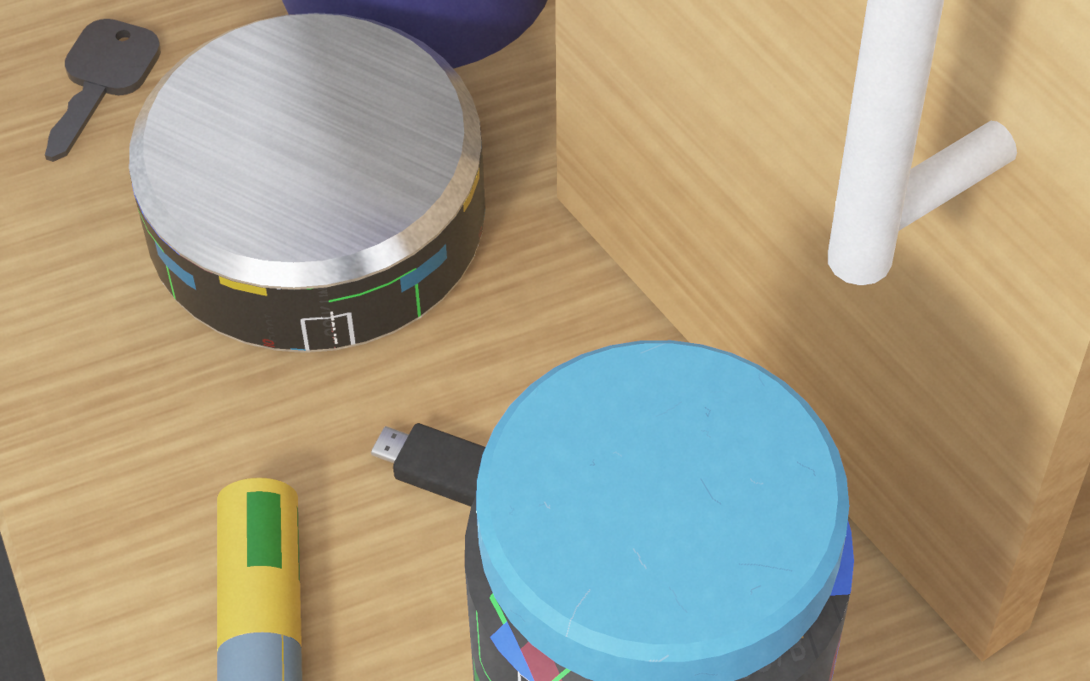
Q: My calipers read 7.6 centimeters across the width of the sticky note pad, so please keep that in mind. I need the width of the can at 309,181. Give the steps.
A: Distance ≈ 54.2 cm
Opposite edges: (134, 195), (483, 170)
Size in the image = √((483 − 134)² + (195 − 170)²) = 350 px
Focal length ≈ 2280 px
Physical size = distance × size in the image ÷ focal length = 54.2 × 350 ÷ 2280 = 8.3 cm
